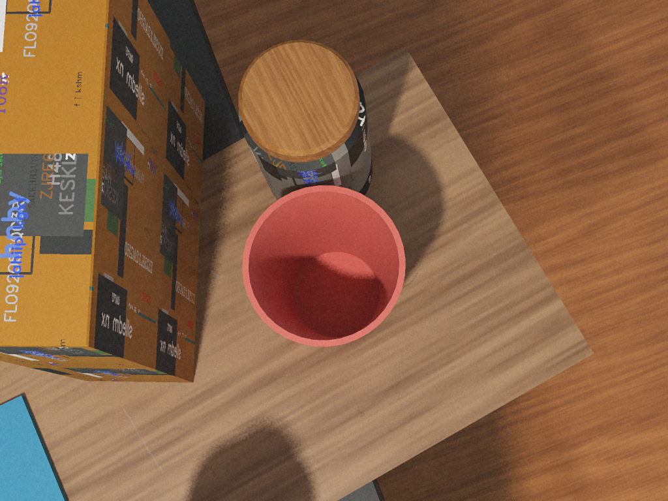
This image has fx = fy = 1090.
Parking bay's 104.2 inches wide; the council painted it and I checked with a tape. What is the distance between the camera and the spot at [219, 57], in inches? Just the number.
54.9
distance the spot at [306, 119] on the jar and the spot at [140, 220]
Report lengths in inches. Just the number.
3.5
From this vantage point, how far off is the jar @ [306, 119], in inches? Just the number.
19.8
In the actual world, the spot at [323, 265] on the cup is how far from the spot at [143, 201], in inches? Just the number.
6
